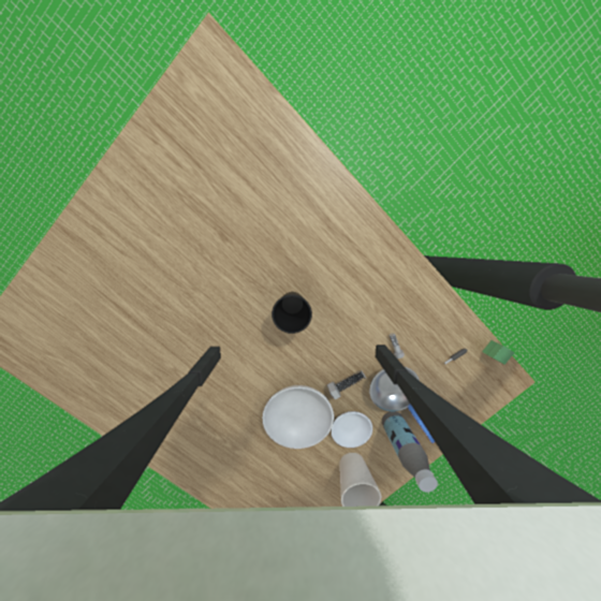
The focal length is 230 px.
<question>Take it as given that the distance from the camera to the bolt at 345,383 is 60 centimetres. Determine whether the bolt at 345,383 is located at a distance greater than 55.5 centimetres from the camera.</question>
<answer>yes</answer>
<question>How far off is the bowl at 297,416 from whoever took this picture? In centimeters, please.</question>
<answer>64.5</answer>
